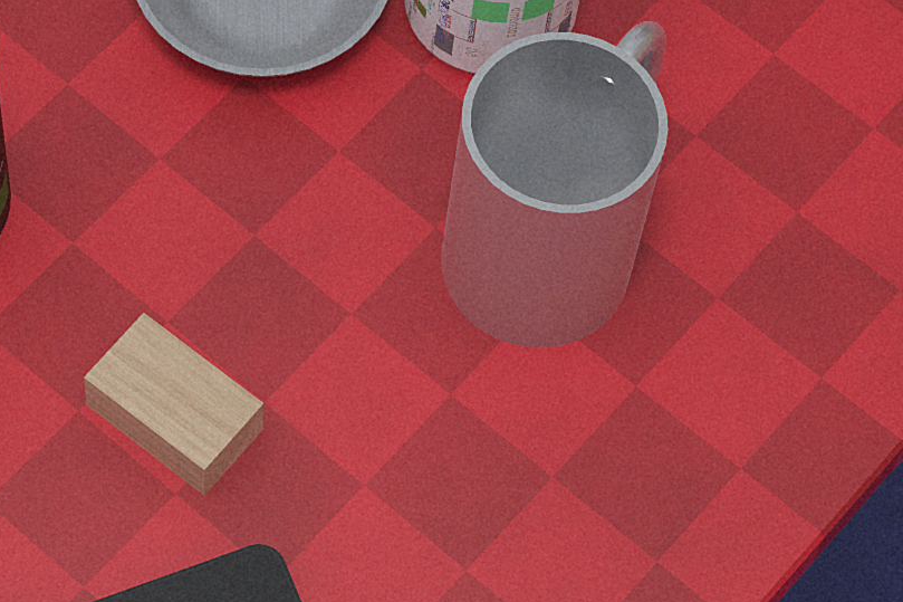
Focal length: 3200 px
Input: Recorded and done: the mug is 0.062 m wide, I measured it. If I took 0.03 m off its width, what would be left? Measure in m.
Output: 0.032 m.
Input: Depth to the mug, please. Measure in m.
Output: Approx. 1.072 m.
